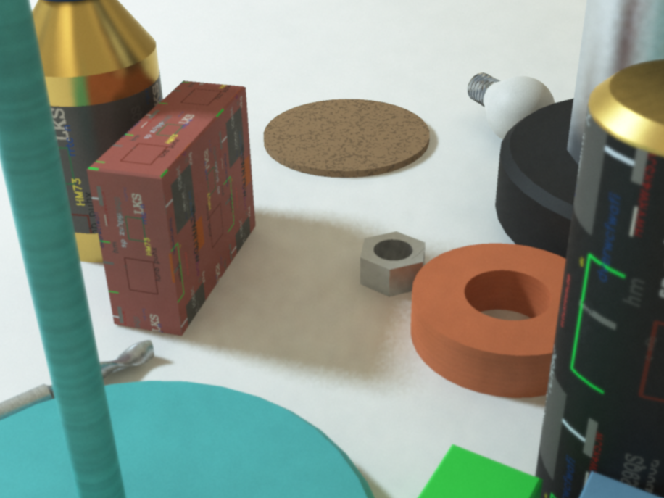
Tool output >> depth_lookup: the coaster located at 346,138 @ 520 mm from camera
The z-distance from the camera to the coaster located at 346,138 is 520 mm.
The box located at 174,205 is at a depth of 347 mm.
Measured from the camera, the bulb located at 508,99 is 496 mm away.
